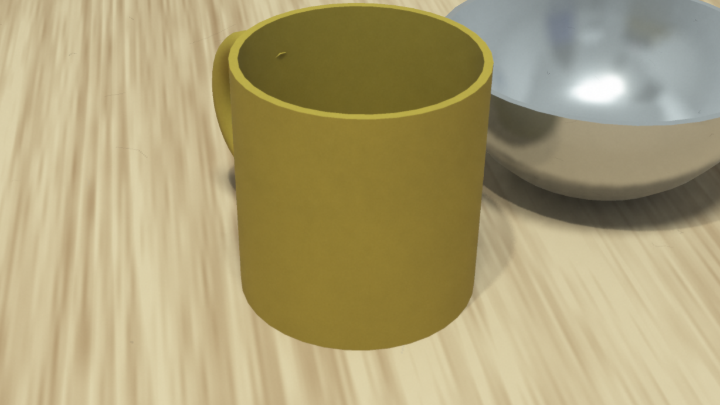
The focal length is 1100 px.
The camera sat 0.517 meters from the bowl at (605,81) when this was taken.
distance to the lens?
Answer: 0.517 meters.
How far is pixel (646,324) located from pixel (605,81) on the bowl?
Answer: About 0.16 meters.
